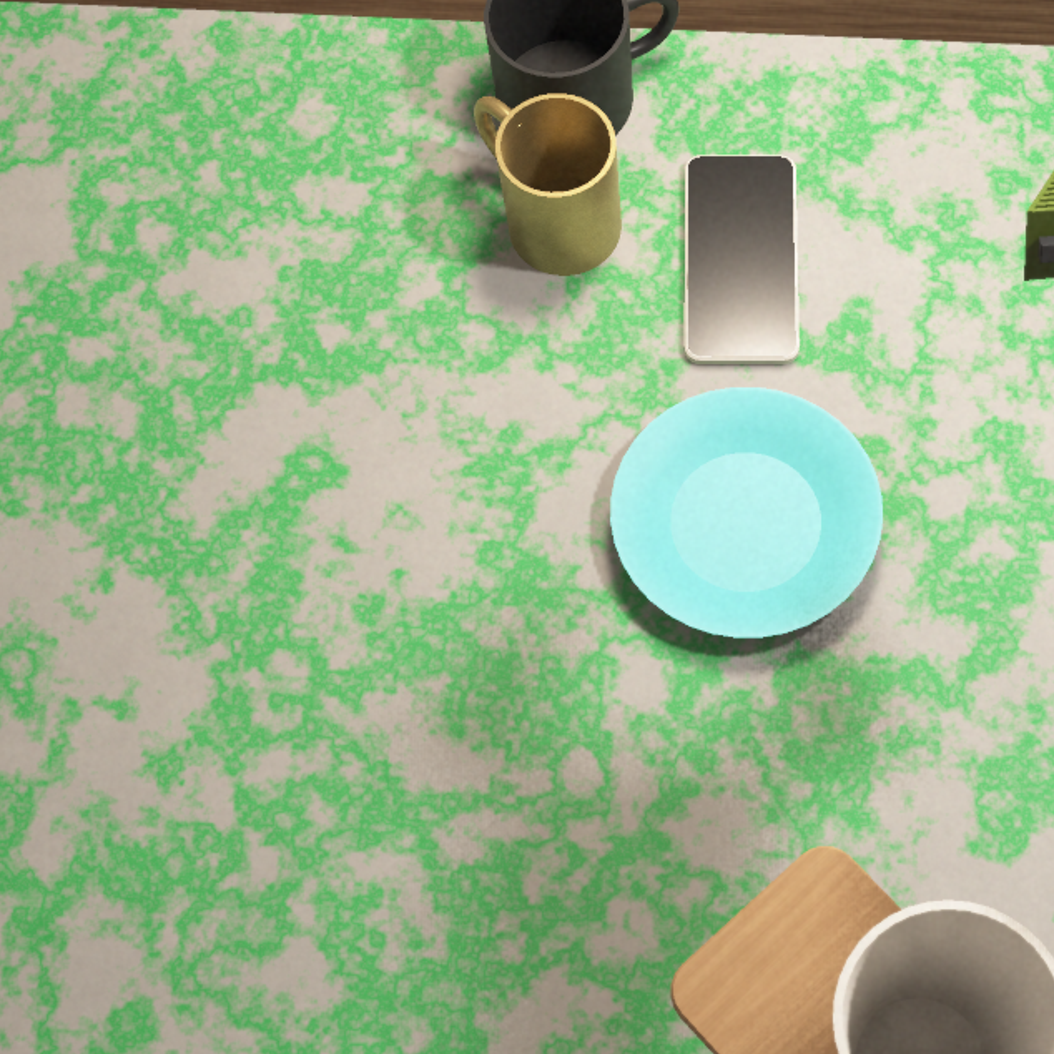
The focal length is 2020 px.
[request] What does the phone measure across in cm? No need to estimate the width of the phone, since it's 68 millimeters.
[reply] 6.8 cm
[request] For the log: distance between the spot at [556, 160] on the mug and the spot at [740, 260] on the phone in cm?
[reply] 12.9 cm
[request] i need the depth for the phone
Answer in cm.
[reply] 123.2 cm
